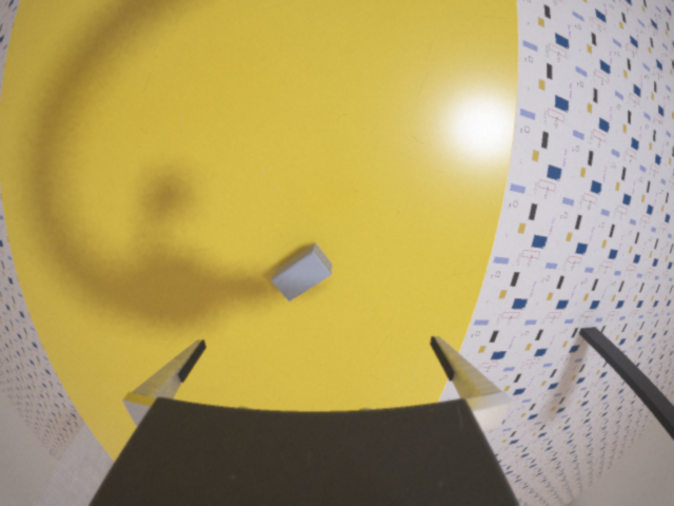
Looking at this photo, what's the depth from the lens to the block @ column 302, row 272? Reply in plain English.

That's 198 millimetres.

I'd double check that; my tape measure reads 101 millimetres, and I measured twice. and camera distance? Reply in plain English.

The depth is 101 millimetres.

